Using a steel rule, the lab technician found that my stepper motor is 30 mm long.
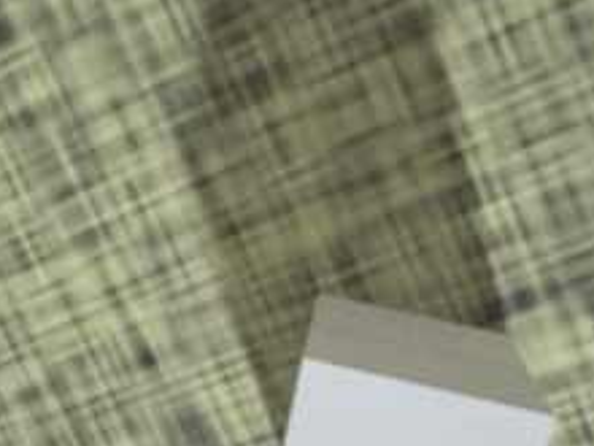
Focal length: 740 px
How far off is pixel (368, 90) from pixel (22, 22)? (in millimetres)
102
